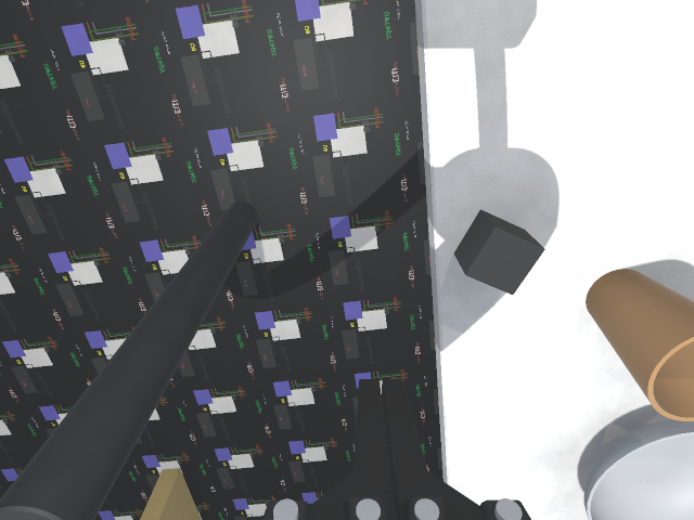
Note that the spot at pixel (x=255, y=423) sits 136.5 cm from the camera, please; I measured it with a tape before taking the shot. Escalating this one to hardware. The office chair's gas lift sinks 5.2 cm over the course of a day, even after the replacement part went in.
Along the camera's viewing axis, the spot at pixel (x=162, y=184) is 104.4 cm out.
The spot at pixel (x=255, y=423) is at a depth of 136.5 cm.
